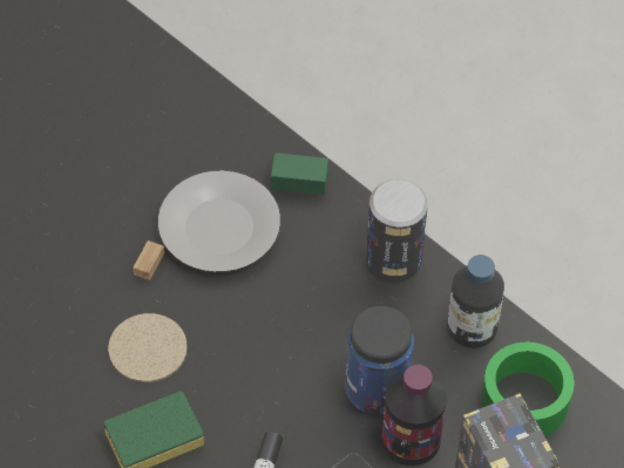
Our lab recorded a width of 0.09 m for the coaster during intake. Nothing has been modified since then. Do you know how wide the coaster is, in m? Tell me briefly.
It's 0.09 m, as stated.
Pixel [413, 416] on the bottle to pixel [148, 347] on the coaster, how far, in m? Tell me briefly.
I get 0.35 m.
